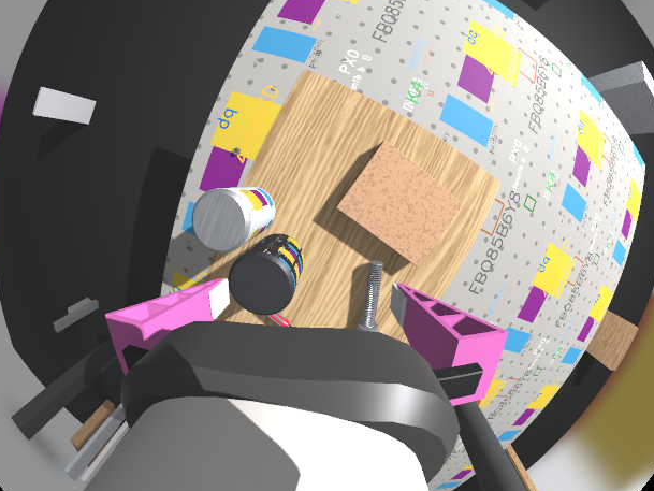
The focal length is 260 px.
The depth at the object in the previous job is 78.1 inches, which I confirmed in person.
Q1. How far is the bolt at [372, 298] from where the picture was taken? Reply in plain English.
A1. 14 inches or so.

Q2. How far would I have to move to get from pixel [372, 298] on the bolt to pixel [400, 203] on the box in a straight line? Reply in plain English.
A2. Just about 5.4 inches.

